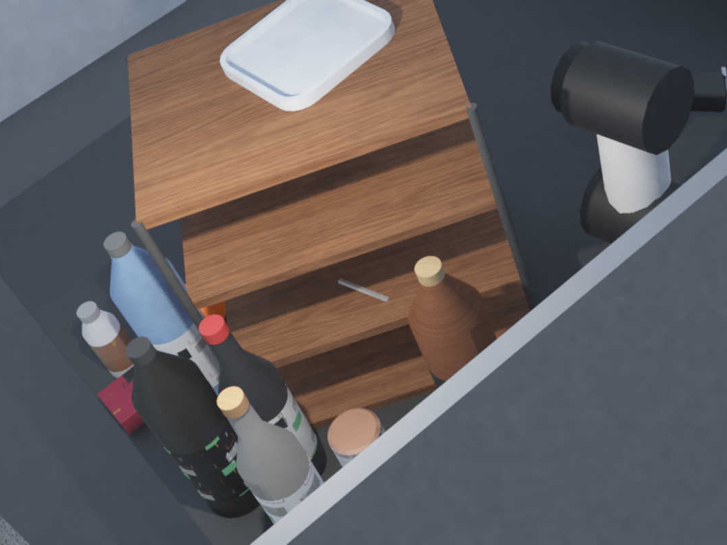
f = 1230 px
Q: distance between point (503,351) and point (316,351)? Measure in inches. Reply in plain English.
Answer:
As the crow flies, point (503,351) to point (316,351) is 24.9 in.
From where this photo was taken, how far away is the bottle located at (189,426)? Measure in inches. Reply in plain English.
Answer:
The range from the camera to the bottle located at (189,426) is 56.7 in.
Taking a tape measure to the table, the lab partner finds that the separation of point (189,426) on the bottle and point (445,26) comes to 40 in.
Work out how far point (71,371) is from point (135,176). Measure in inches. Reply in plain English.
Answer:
As the crow flies, point (71,371) to point (135,176) is 69.7 in.
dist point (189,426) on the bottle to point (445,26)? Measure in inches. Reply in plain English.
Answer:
The Euclidean distance from point (189,426) on the bottle to point (445,26) measures 40 in.
